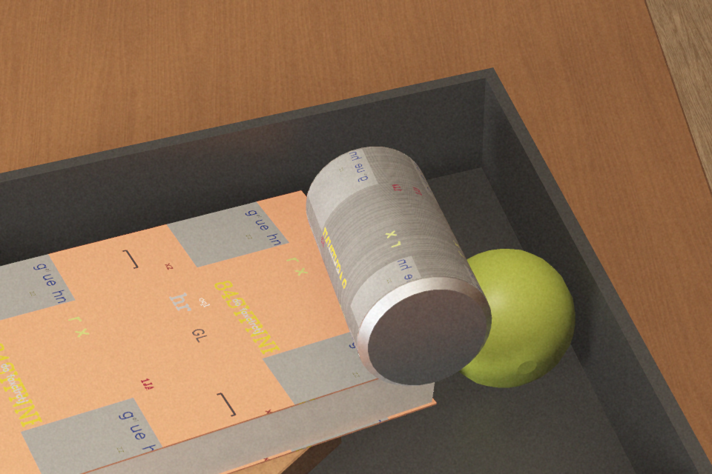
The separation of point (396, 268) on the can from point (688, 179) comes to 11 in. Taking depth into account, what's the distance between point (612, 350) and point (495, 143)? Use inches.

approx. 6.8 in

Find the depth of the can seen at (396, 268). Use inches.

approx. 26.1 in

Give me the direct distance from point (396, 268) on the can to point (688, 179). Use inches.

11 in

